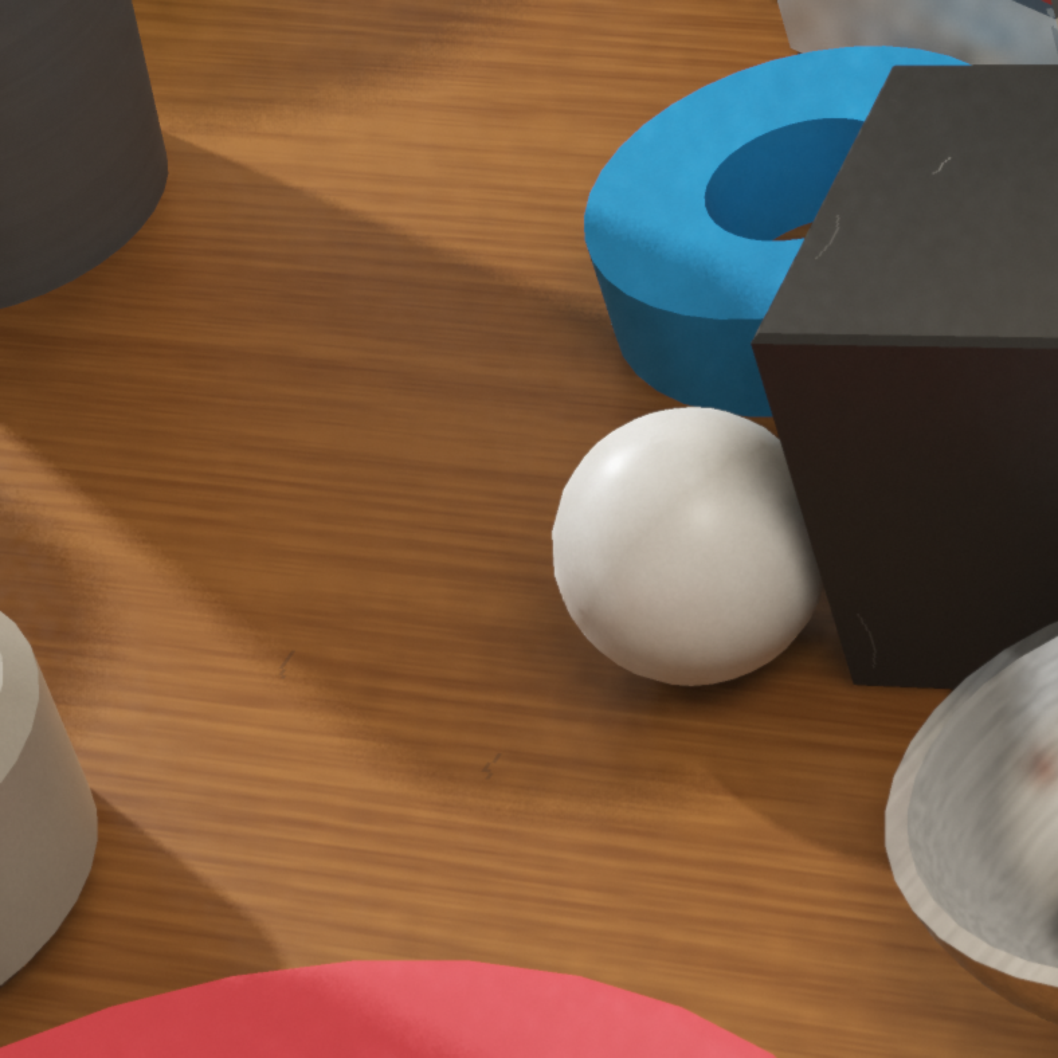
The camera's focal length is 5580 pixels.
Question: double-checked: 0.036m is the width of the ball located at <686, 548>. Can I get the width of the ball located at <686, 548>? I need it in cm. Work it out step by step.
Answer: Real size = 3.6 cm (as stated)
No estimate is needed, so the answer is 3.6 cm.
